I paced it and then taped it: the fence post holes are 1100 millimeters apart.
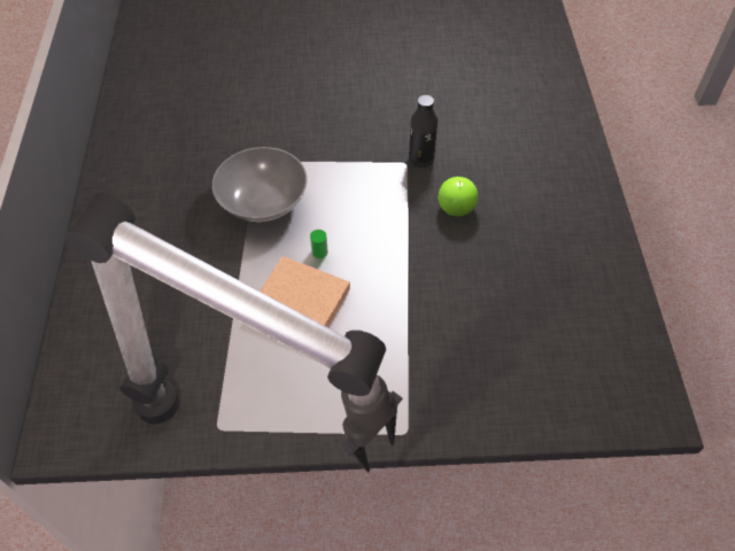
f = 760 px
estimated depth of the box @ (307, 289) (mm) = 1364
